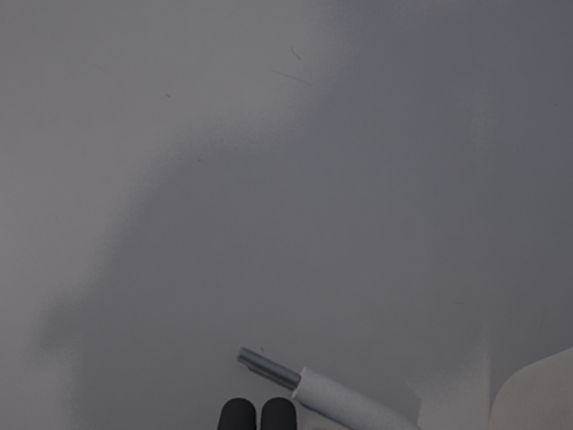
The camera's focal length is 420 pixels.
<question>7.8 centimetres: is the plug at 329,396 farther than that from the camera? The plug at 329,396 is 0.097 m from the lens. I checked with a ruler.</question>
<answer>Yes.</answer>
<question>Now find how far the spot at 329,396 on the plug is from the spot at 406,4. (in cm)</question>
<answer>15.8</answer>
